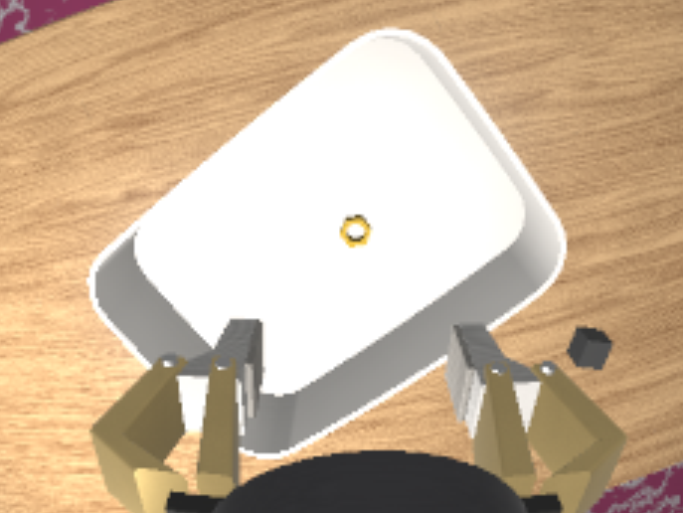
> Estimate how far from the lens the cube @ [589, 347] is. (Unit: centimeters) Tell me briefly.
The cube @ [589, 347] sits about 39.3 cm away.
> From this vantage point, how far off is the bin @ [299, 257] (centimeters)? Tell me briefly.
Looks like 39.1 cm.
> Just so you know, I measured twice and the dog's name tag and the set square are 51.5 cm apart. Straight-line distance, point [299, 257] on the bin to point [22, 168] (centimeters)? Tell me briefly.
Looks like 22.8 cm.
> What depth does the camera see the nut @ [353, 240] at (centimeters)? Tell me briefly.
Estimated at 37.8 cm.
